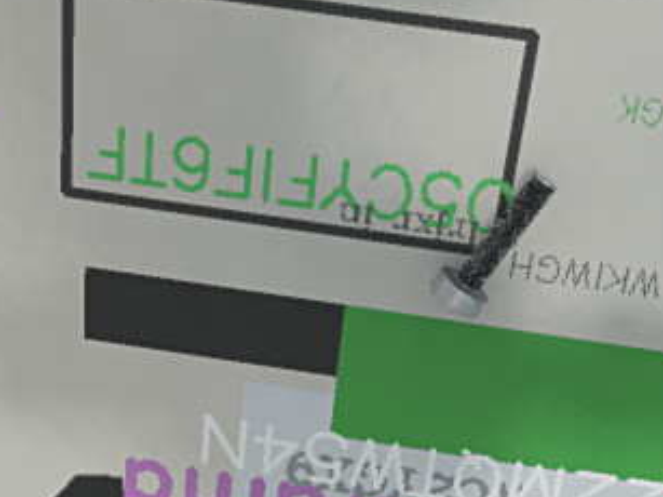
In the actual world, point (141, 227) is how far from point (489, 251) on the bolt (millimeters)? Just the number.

97

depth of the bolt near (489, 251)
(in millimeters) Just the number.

206

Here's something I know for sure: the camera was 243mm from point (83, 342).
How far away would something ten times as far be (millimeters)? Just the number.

2430

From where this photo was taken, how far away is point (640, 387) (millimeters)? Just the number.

223

